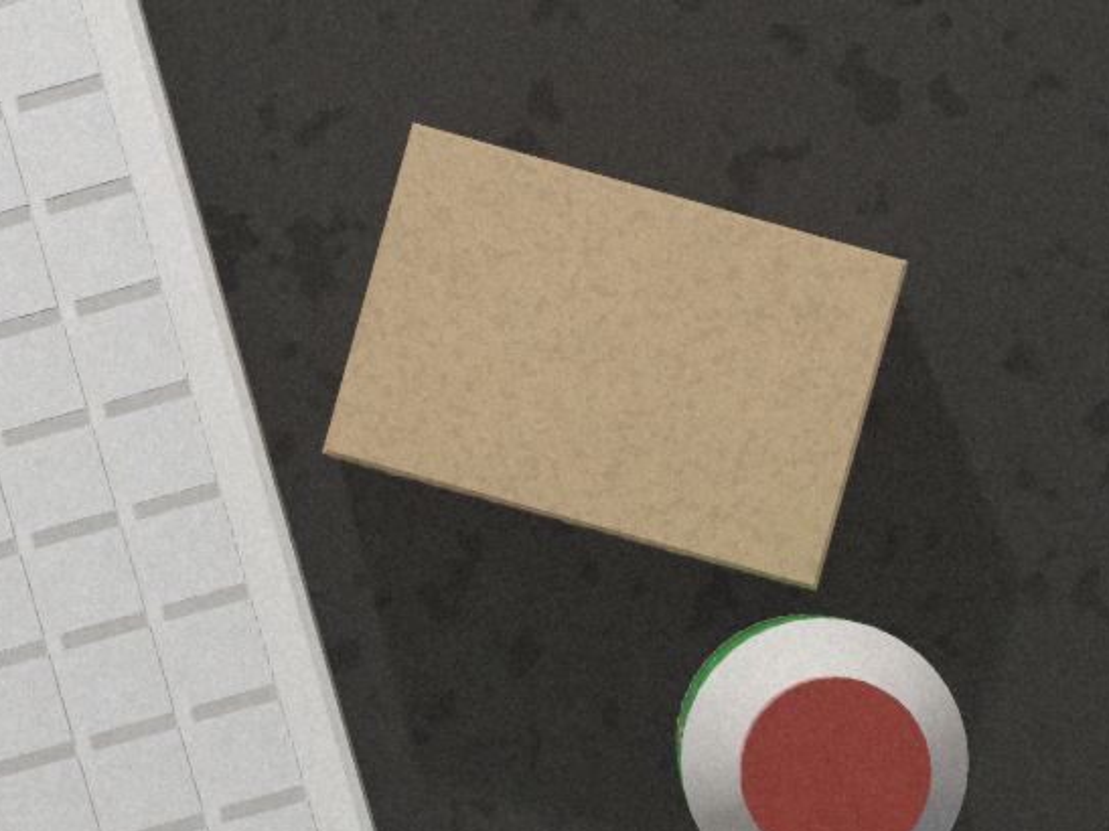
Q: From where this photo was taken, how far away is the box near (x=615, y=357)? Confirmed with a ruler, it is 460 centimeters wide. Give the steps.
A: 460 centimeters can't be right, so I'll go by the picture.
Actual span ≈ 5.9 cm
Edges: (568, 521), (660, 193)
Span in pixels = √((660 − 568)² + (521 − 193)²) = 341 px
Focal length ≈ 4650 px
Distance = focal length × actual span / span in pixels = 4650 × 5.9 / 341 = 80.5 cm
